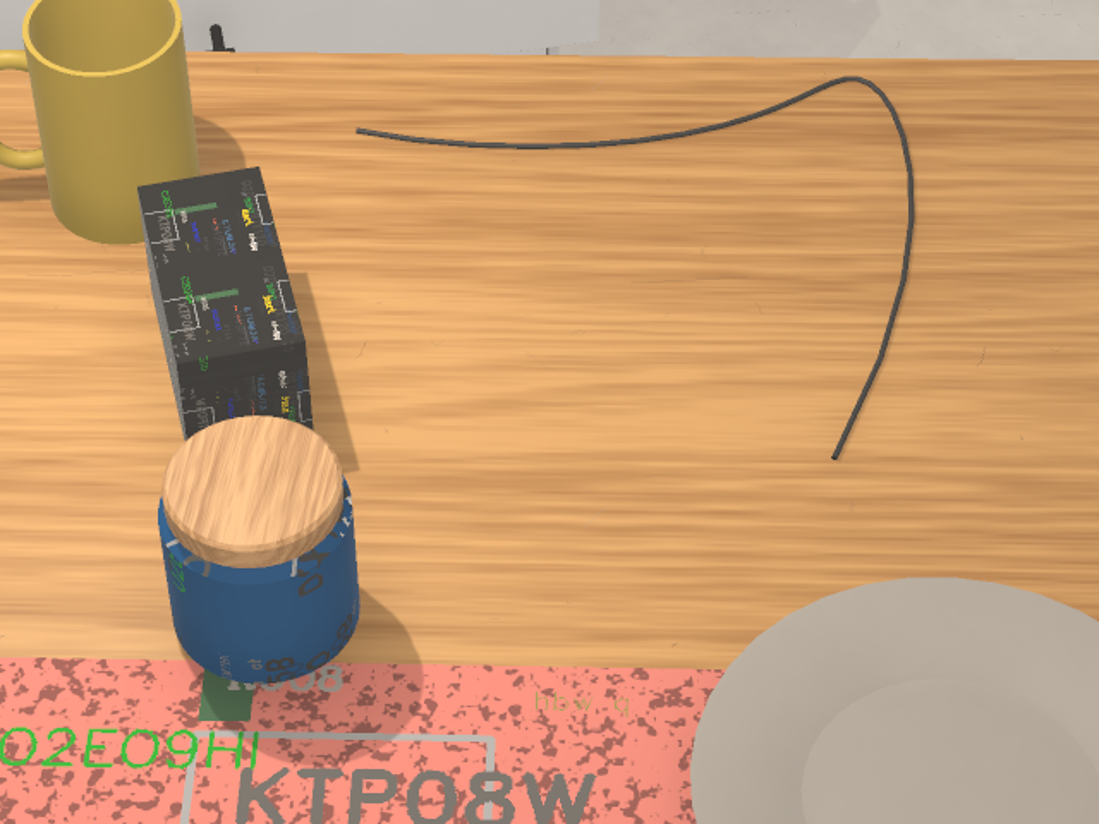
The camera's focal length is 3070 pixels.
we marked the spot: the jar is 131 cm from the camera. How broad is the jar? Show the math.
Depth ≈ 131.0 cm, as given
Edge pixels: (164, 557), (354, 542)
Size in pixels = √((354 - 164)² + (557 - 542)²) = 191 px
Actual size = depth · size in pixels / focal length = 131.0 · 191 / 3070 = 8.2 cm
